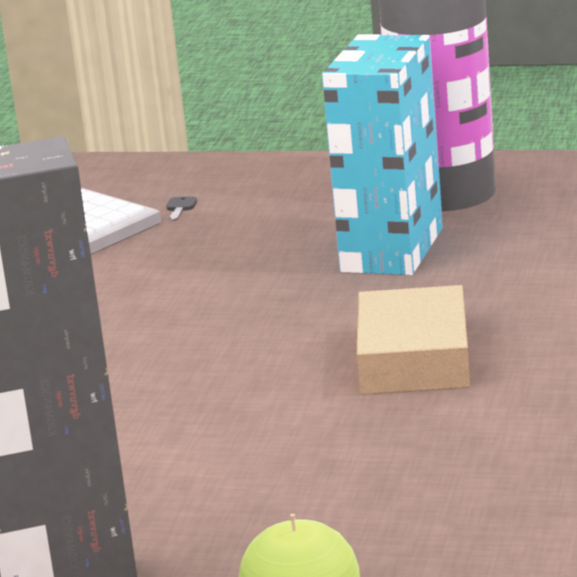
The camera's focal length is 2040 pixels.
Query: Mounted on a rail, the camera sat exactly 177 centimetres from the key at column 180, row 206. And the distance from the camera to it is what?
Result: 177 centimetres
